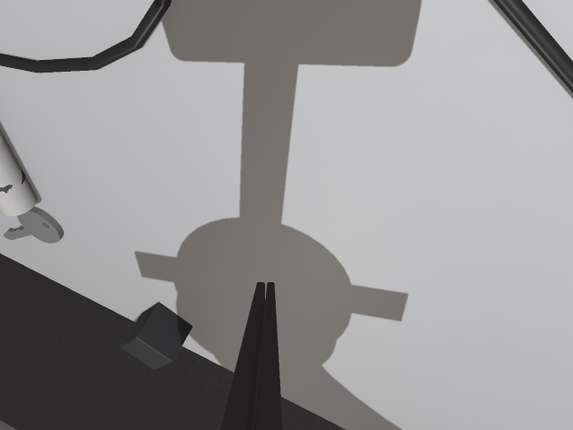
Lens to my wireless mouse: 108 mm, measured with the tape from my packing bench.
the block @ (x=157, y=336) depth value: 295 mm
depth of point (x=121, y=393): 2442 mm
